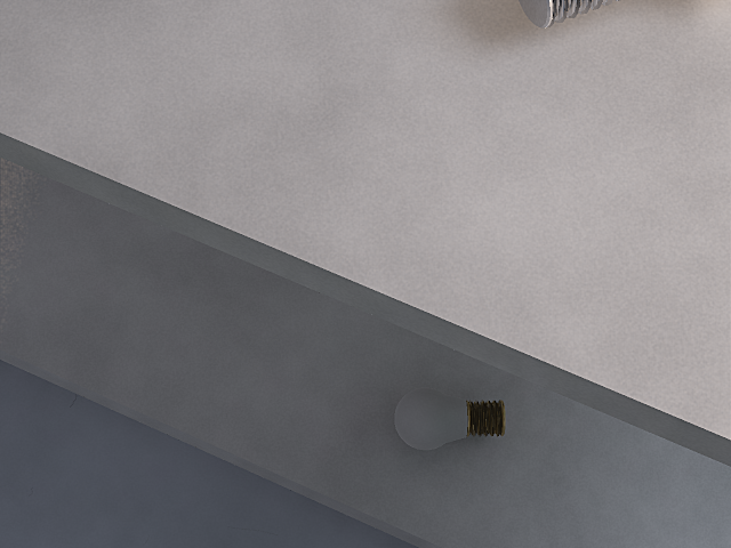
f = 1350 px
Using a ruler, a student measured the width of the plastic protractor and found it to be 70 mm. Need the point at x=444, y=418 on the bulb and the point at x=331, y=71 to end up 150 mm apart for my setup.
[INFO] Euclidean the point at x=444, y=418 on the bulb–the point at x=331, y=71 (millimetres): 194
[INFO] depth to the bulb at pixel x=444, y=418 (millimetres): 491
